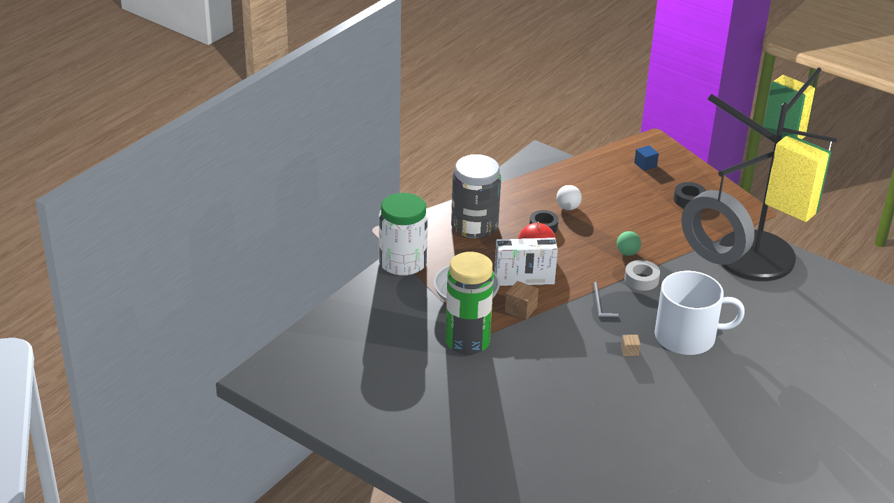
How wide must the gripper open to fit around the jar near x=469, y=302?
0.07 m
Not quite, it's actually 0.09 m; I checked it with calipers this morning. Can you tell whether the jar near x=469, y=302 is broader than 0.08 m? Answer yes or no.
yes
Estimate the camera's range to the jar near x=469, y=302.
2.84 m
